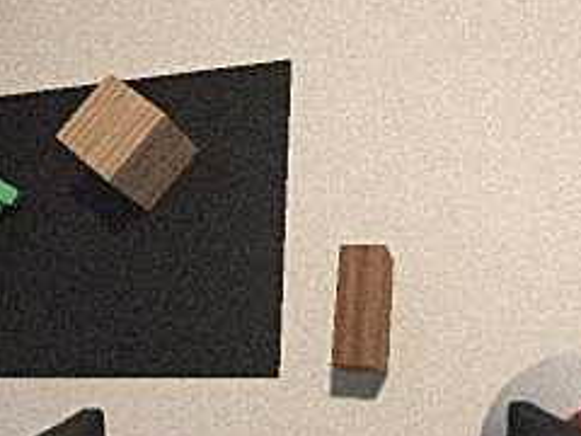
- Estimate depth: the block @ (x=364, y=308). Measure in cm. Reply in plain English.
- Along the camera's viewing axis, the block @ (x=364, y=308) is 34.4cm out.
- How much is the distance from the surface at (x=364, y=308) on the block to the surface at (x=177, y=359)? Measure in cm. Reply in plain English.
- Taking depth into account, the surface at (x=364, y=308) on the block and the surface at (x=177, y=359) are 12.5cm apart.
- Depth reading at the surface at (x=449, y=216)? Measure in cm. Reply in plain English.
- The surface at (x=449, y=216) has a depth from the camera of 38.2cm.
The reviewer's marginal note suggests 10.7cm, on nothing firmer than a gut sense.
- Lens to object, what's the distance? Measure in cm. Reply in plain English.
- The z-distance from the camera to the surface at (x=449, y=216) is 38.2cm.
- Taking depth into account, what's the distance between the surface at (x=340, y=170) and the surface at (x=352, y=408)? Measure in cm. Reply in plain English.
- Between the surface at (x=340, y=170) and the surface at (x=352, y=408), the distance is 14.3cm.
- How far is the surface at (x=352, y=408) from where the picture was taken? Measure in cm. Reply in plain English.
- The z-distance from the camera to the surface at (x=352, y=408) is 36.1cm.
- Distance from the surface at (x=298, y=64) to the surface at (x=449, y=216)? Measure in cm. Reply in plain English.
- In the real scene, the surface at (x=449, y=216) and the surface at (x=298, y=64) are separated by 14.6cm, point to point.
